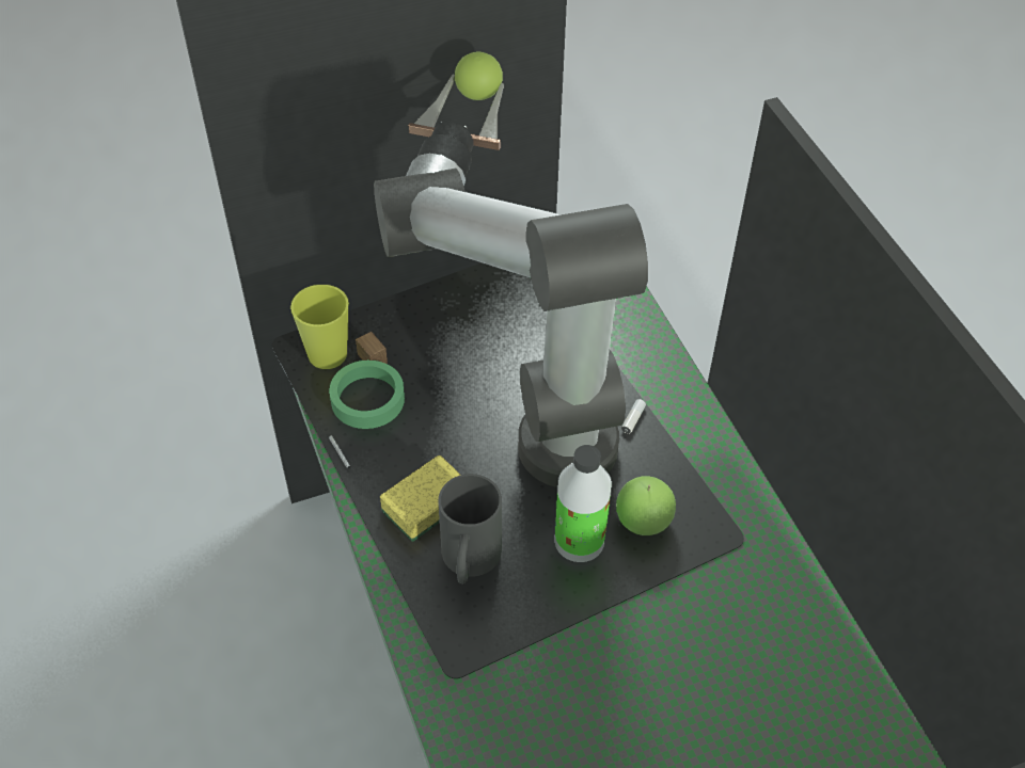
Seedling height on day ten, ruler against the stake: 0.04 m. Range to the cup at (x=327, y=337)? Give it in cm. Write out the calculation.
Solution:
Physical size ≈ 6.5 cm
Opposite edges: (297, 326), (347, 326)
Apparent size = 347 - 297 = 50 px
Focal length ≈ 1270 px
Distance = focal length * physical size / apparent size = 1270 * 6.5 / 50 = 165.1 cm
